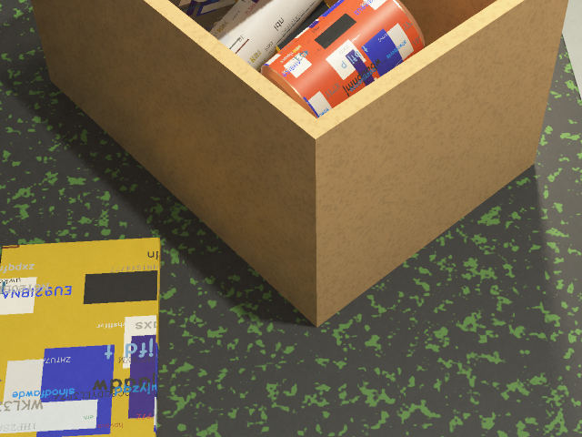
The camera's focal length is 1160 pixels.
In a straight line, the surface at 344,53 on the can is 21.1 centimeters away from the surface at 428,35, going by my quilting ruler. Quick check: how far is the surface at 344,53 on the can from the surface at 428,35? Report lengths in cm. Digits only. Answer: 21.1
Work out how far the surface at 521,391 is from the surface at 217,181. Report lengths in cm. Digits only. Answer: 30.6
